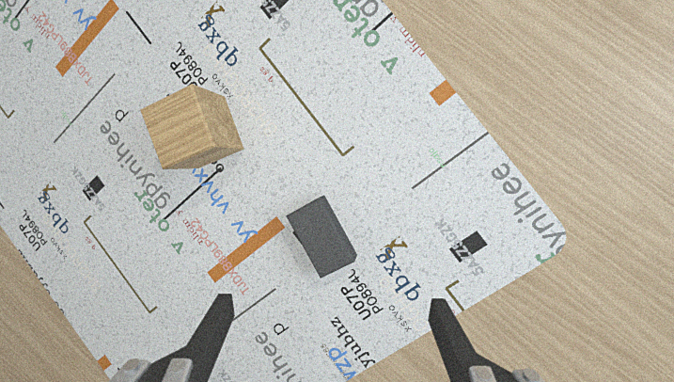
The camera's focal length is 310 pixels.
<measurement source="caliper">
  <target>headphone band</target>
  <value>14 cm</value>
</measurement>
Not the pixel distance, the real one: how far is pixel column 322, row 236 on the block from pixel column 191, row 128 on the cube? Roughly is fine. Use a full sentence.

Between pixel column 322, row 236 on the block and pixel column 191, row 128 on the cube, the distance is 11 cm.

